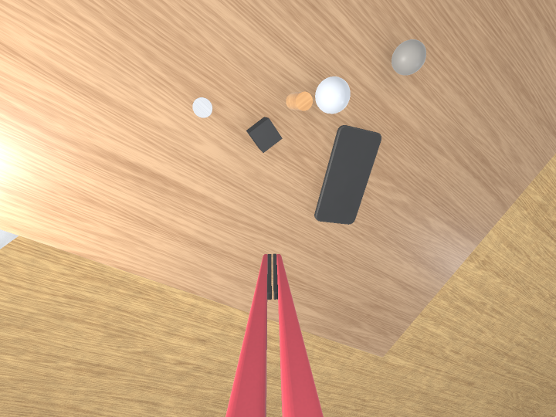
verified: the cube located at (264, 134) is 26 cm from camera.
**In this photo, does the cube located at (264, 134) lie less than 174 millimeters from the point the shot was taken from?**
Nope

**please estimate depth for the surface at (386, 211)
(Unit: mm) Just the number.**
360

